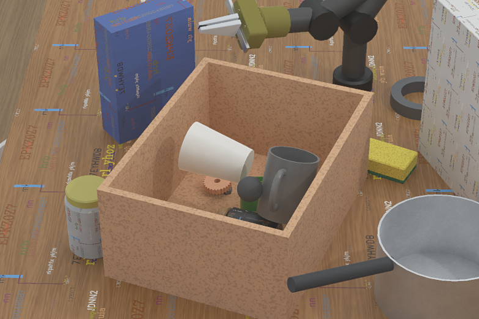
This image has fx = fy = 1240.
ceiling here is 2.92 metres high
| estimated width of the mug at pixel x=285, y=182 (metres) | 0.07 |
